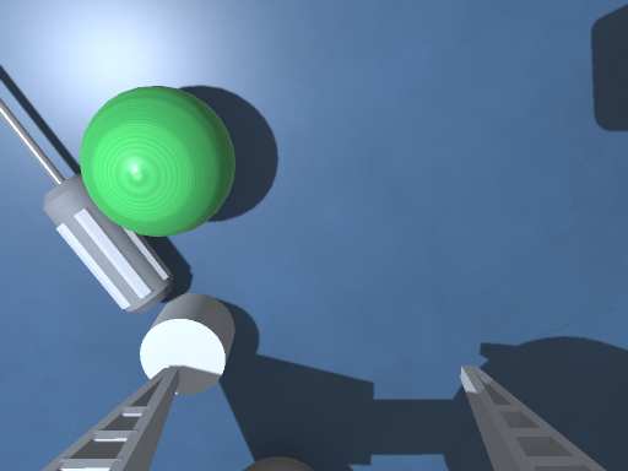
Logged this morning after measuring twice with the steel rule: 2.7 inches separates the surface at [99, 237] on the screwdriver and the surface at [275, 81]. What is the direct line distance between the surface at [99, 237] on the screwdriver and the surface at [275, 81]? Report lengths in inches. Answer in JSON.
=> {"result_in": 2.7}
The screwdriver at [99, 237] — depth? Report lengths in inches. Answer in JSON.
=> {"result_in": 6.3}
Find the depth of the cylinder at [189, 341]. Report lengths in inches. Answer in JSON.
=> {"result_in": 6.6}
